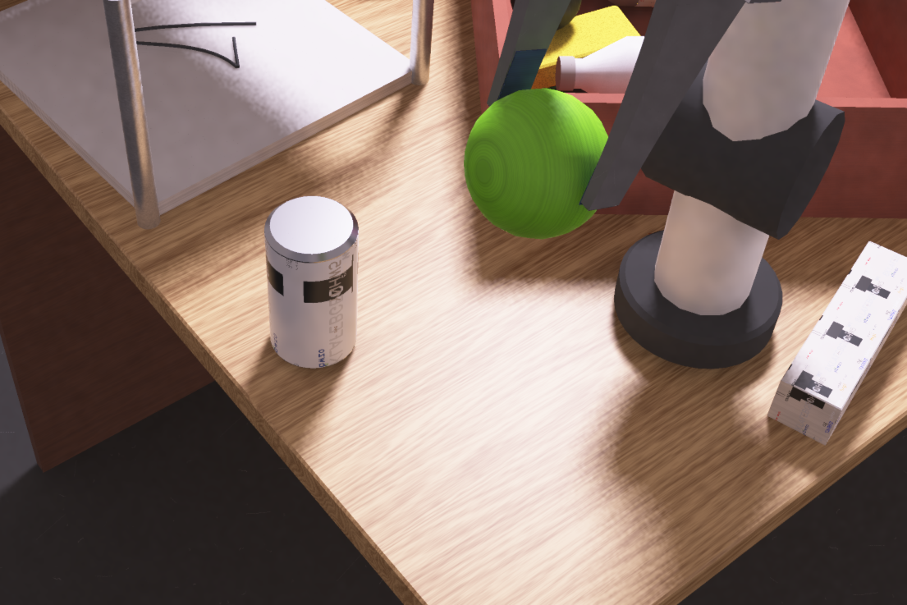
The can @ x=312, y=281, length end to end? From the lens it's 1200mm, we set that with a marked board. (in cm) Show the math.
Depth ≈ 120.0 cm, as given
Edge pixels: (311, 196), (311, 368)
Apparent size = 368 - 196 = 172 px
Focal length ≈ 1270 px
Real size = depth × apparent size / focal length = 120.0 × 172 / 1270 = 16.3 cm
